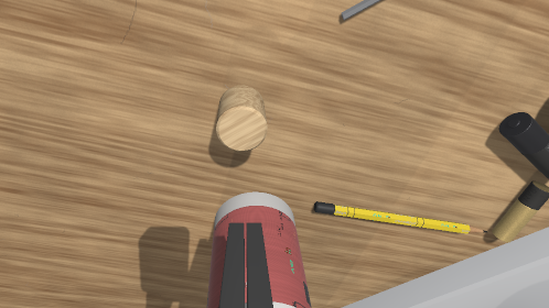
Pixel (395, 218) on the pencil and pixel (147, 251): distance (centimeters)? 19.6 centimeters
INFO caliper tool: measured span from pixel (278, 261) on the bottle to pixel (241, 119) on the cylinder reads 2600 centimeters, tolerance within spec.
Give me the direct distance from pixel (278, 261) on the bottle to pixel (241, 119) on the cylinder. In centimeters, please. Roughly 8.5 centimeters. The 2600 centimeters figure must have the wrong number or unit.
